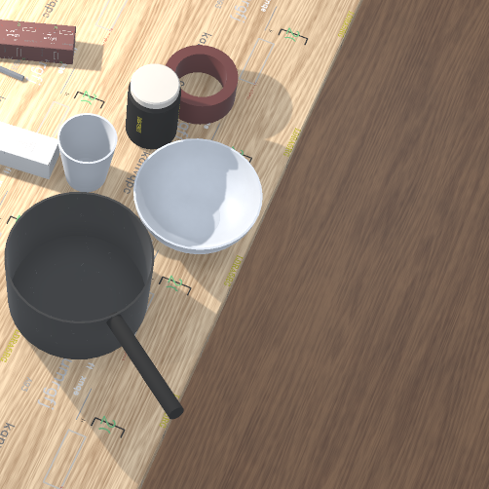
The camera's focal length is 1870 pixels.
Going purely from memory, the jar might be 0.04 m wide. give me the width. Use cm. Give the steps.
Distance ≈ 263.1 cm
Edge pixels: (126, 104), (178, 108)
Apparent size = √((178 - 126)² + (108 - 104)²) = 52 px
Actual size = distance · apparent size / focal length = 263.1 · 52 / 1870 = 7.3 cm
